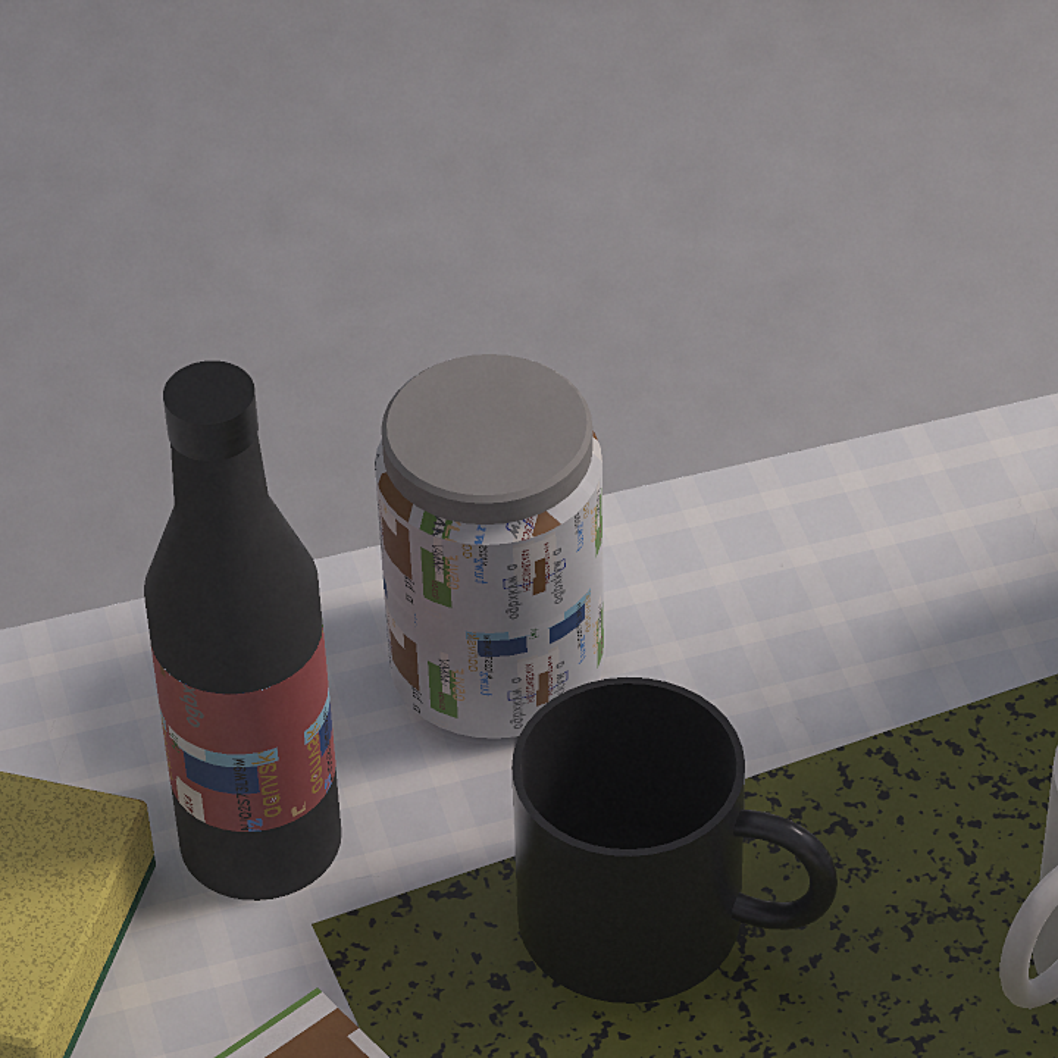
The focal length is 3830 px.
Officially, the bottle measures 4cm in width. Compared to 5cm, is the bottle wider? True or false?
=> False.
